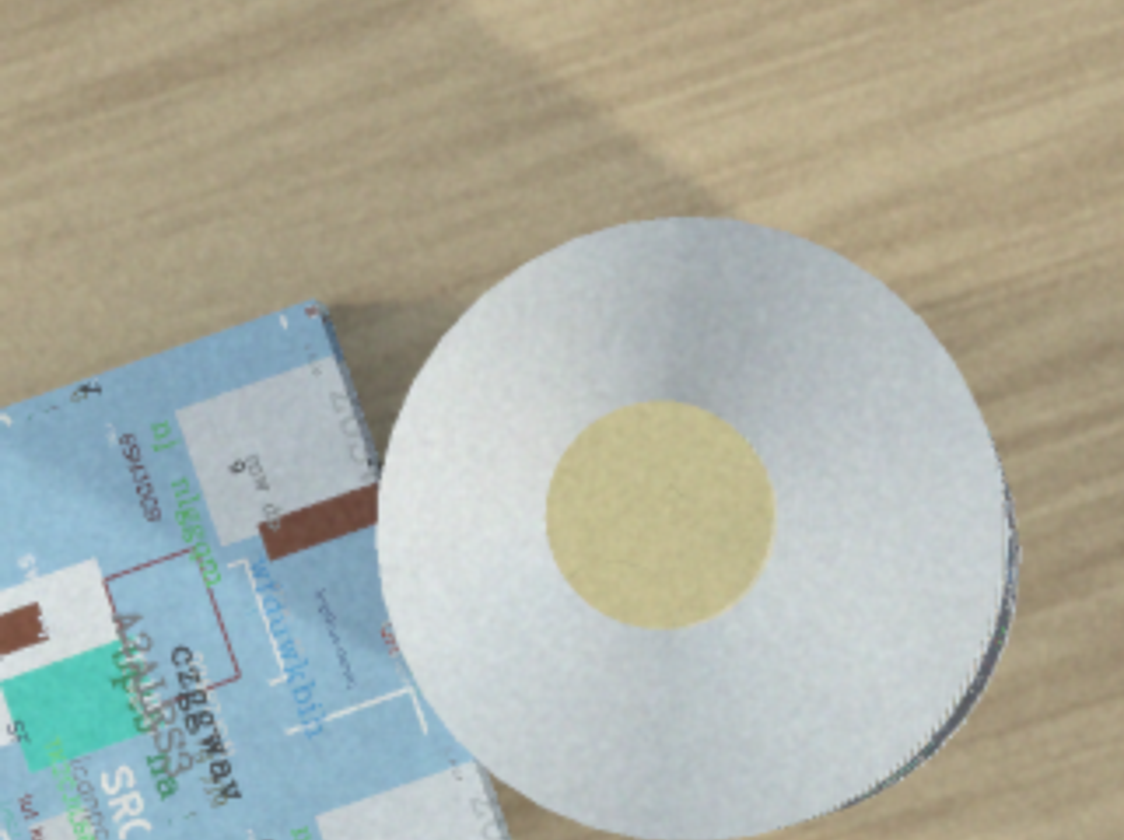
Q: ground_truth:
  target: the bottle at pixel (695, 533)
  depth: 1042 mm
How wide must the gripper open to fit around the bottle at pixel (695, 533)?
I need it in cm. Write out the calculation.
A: Distance = 104.2 cm (your figure)
Edges: (415, 670), (966, 395)
Size in pixels = √((966 - 415)² + (670 - 395)²) = 616 px
Focal length ≈ 8460 px
Actual size = distance × size in pixels / focal length = 104.2 × 616 / 8460 = 7.6 cm
